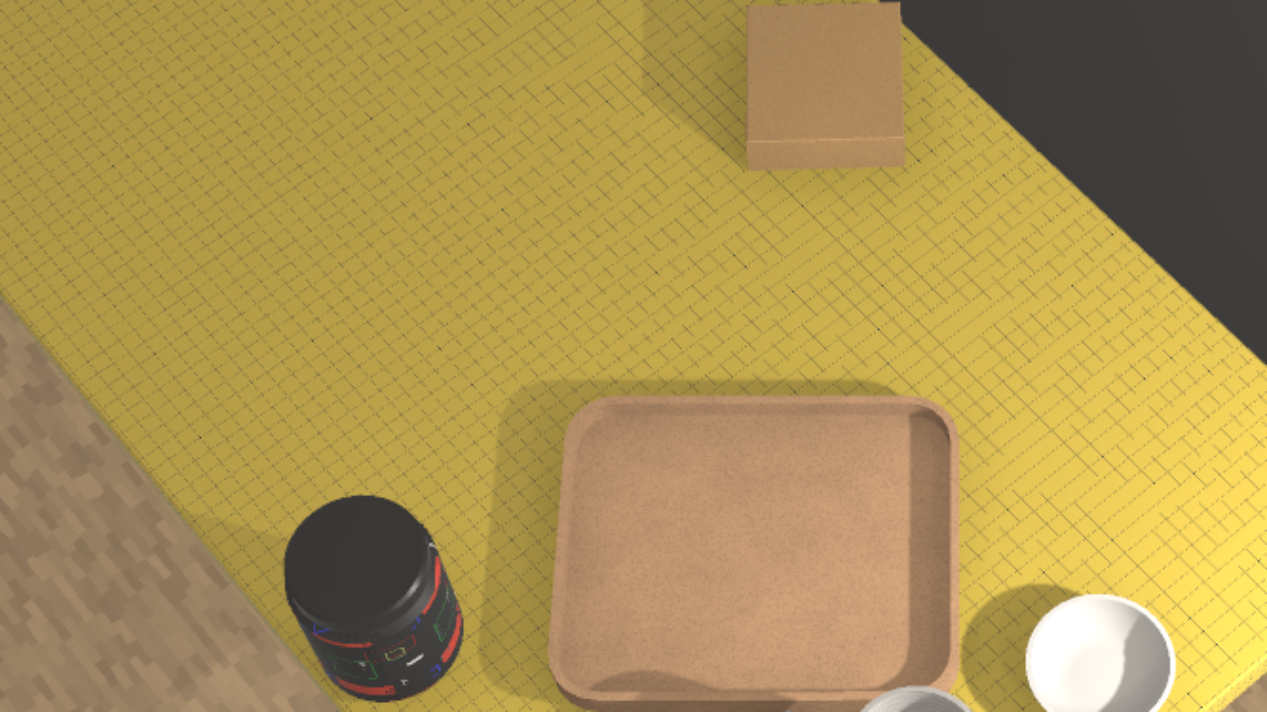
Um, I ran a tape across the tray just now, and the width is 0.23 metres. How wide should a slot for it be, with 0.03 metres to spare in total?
0.26 metres.
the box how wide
0.1 metres.
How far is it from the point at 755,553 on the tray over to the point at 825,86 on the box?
0.31 metres.
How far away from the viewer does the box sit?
1.65 metres.
